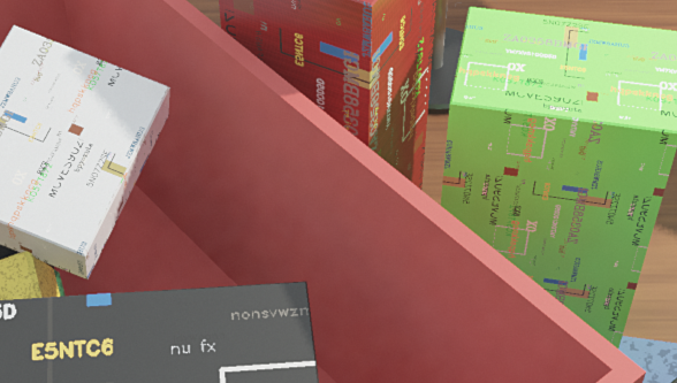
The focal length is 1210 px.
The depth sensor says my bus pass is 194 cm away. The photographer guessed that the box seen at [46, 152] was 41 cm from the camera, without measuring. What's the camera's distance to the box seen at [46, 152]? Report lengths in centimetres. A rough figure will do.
50 cm
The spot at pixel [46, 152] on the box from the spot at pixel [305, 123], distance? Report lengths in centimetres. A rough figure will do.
11 cm
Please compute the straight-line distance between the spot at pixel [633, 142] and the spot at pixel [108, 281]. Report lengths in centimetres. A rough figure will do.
29 cm
